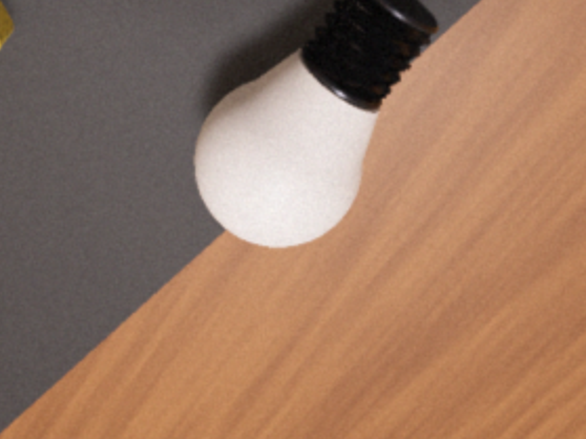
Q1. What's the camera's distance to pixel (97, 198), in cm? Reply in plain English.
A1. The camera sees pixel (97, 198) at a depth of 30.9cm.

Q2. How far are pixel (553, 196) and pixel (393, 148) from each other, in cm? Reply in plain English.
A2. The direct distance between pixel (553, 196) and pixel (393, 148) works out to 5.1cm.

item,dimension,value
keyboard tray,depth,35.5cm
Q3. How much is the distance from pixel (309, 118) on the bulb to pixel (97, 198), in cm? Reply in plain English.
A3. Taking depth into account, pixel (309, 118) on the bulb and pixel (97, 198) are 8.7cm apart.

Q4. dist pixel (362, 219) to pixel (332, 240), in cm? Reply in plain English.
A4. A string stretched from pixel (362, 219) to pixel (332, 240) would measure 1.2cm.

